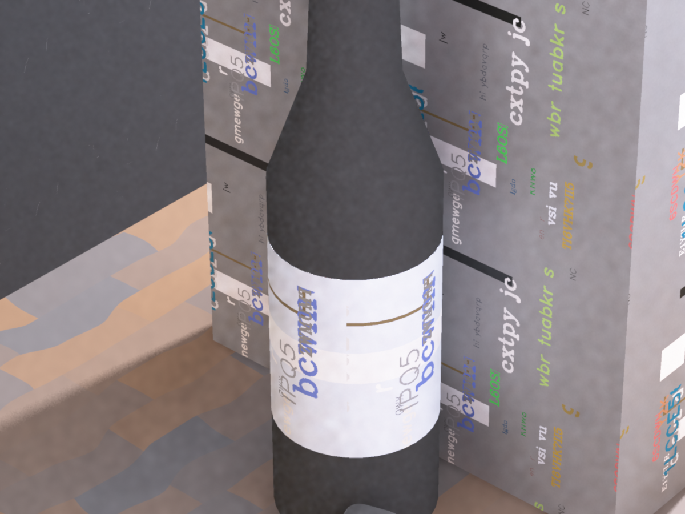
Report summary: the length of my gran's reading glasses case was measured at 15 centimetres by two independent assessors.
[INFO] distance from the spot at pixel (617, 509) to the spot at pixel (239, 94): 20.3 centimetres
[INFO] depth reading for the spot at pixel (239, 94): 103.7 centimetres
